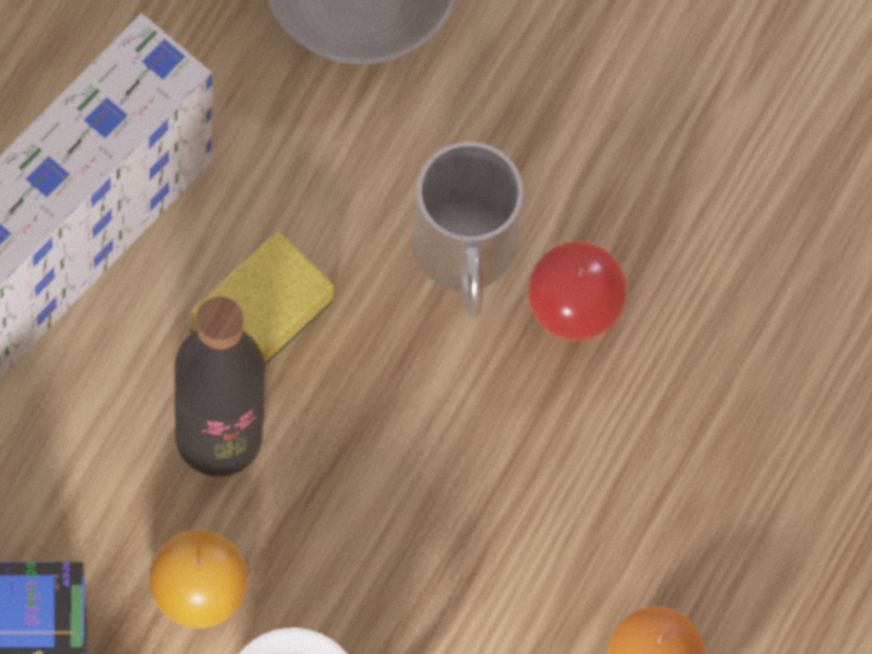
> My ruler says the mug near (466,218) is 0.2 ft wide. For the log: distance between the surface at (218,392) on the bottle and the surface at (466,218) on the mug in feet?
0.8 ft
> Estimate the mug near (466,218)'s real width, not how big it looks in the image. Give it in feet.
0.2 ft
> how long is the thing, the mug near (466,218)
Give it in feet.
0.3 ft
